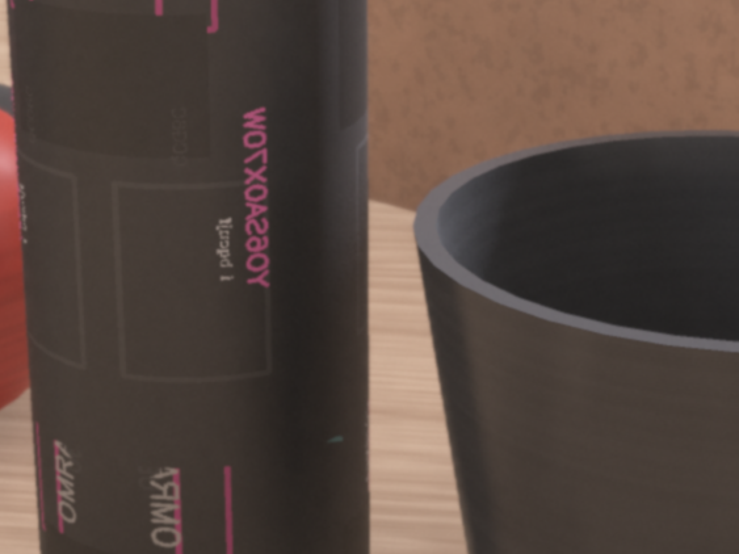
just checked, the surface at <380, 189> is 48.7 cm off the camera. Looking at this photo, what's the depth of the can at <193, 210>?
26.9 cm
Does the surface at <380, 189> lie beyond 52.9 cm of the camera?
No
